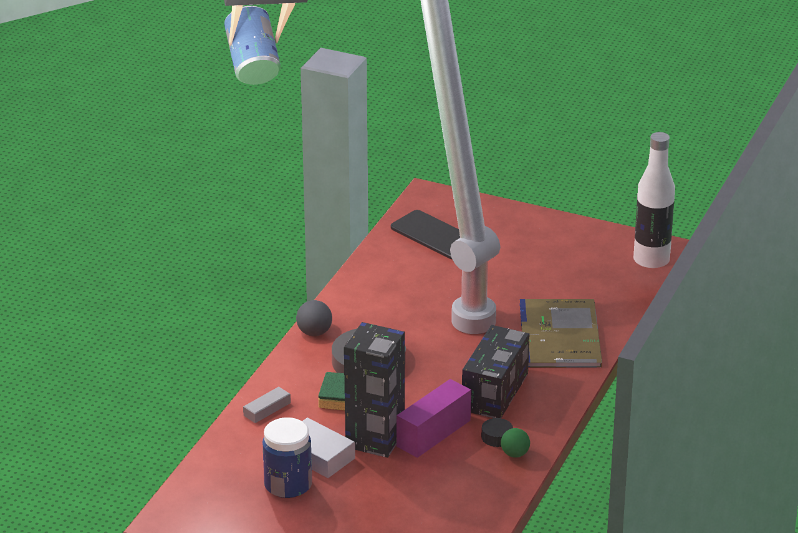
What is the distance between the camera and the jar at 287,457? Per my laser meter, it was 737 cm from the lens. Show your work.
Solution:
Distance ~ 737.0 cm (your figure)
Answer: 737.0 cm
